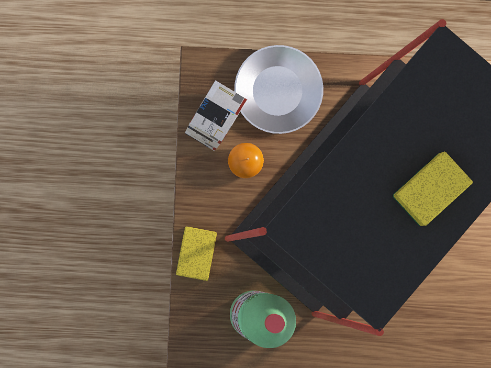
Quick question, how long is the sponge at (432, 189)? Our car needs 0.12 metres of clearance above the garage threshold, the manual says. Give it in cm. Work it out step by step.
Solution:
Distance from the camera ~ 160.1 cm
Edge pixels: (407, 212), (458, 165)
Apparent size = sqrt((458 - 407)**2 + (212 - 165)**2) = 69 px
Focal length ~ 1190 px
Physical size = distance from the camera * apparent size / focal length = 160.1 * 69 / 1190 = 9.3 cm
